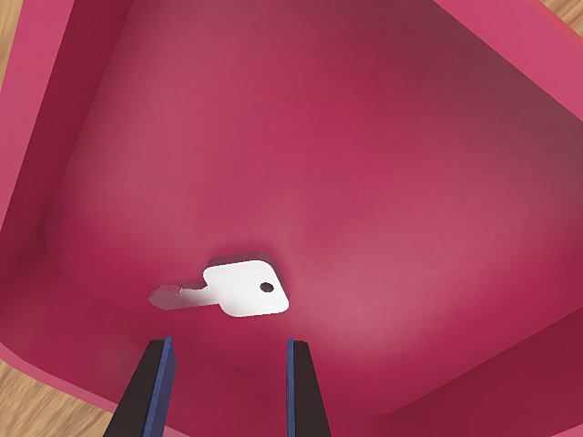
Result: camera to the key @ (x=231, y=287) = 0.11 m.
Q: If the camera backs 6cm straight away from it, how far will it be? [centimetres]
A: 17
